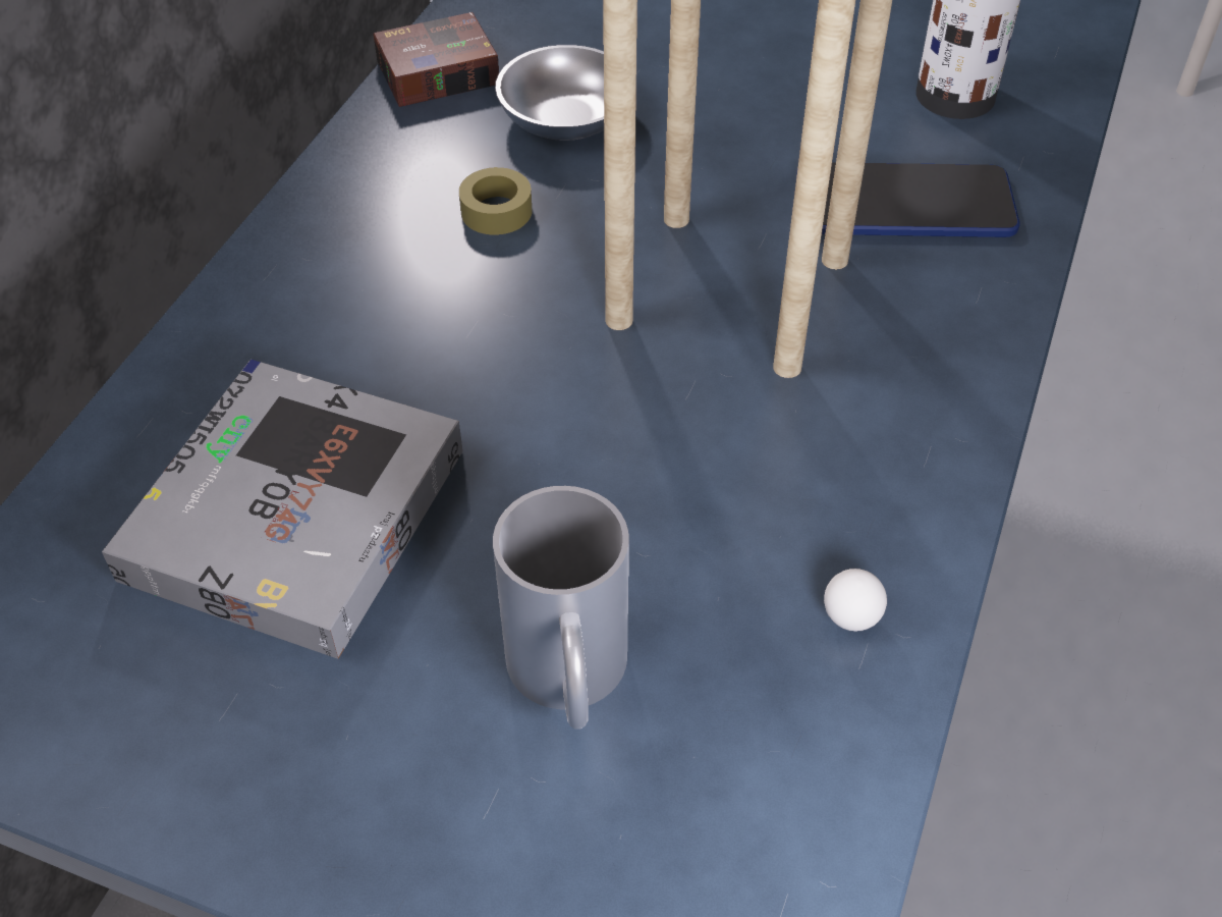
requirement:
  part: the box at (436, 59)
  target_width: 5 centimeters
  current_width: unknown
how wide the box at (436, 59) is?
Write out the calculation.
Depth ≈ 106.7 cm
Edge pixels: (382, 70), (492, 46)
Span in the image = √((492 - 382)² + (70 - 46)²) = 113 px
Focal length ≈ 1400 px
Actual span = depth · span in the image / focal length = 106.7 · 113 / 1400 = 8.6 cm
